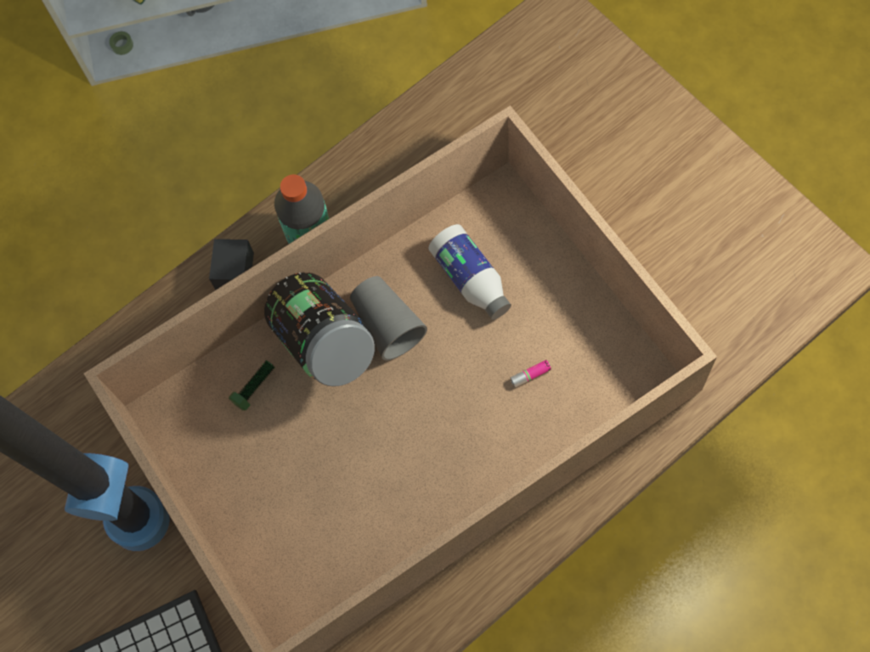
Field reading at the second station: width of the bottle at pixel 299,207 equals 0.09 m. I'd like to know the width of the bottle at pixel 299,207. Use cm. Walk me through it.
Physical size = 9.0 cm (from the question)
There's nothing to calculate: the width is 9.0 cm.
